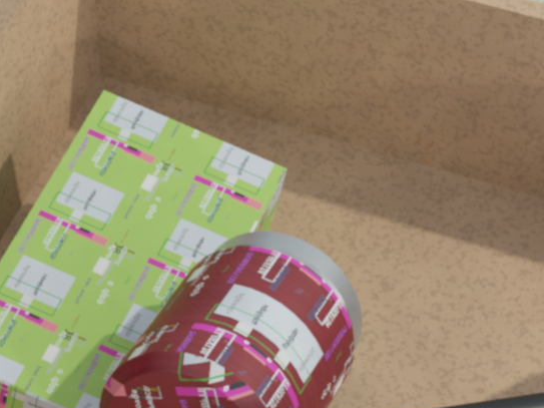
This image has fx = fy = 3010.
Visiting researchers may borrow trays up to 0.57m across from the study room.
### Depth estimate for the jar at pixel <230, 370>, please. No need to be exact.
around 1.19m

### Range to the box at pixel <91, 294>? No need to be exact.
around 1.31m

